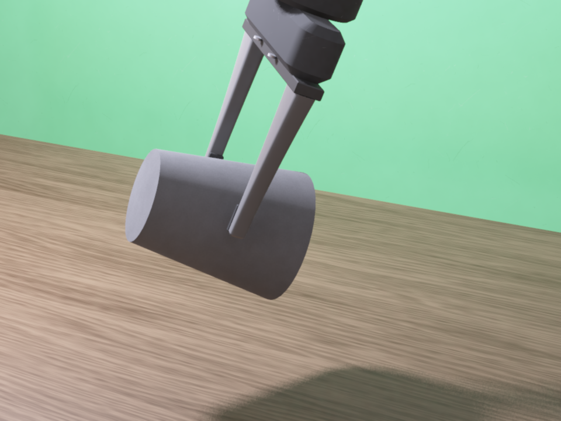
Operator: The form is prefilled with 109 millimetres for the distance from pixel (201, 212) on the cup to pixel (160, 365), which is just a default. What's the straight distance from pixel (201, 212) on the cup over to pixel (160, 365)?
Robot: Looks like 129 millimetres.
